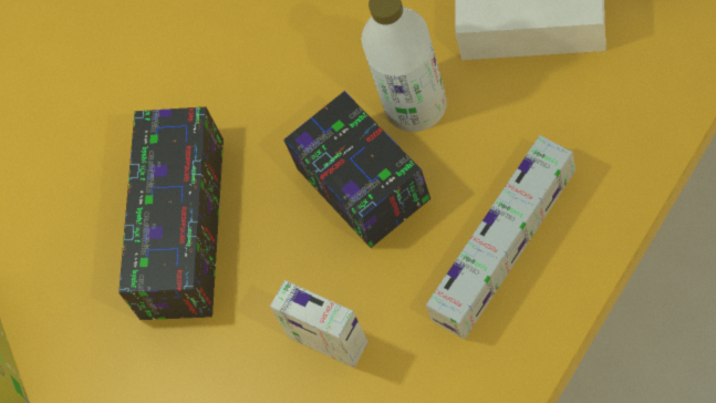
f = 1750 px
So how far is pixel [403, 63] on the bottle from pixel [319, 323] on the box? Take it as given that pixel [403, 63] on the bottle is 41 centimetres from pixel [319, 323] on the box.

Using the given value, 41 centimetres.

